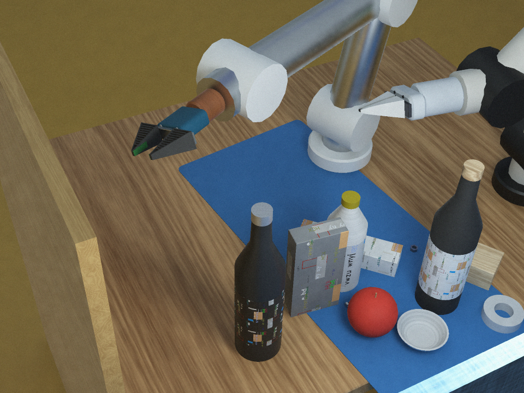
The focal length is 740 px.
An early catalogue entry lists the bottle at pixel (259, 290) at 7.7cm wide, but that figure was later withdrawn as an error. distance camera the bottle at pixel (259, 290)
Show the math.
Physical span: about 7.3 cm
Opposite edges: (234, 282), (285, 282)
Span in pixels = 285 - 234 = 51 px
Depth = focal length * physical span / span in pixels = 740 * 7.3 / 51 = 105.9 cm
